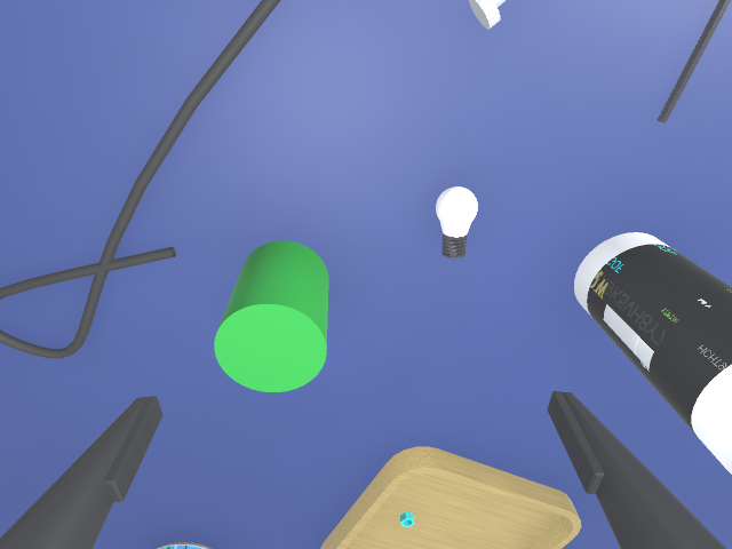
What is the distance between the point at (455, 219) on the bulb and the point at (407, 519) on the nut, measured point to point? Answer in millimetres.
~240mm

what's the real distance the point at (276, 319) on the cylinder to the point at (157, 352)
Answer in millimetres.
~117mm

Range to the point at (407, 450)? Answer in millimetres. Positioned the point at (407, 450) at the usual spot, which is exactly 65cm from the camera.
650mm

